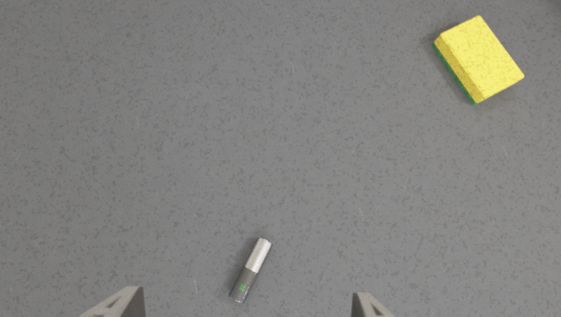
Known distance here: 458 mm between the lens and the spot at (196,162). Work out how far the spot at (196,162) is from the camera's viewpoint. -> 458 mm
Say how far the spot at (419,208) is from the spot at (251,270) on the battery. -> ~223 mm
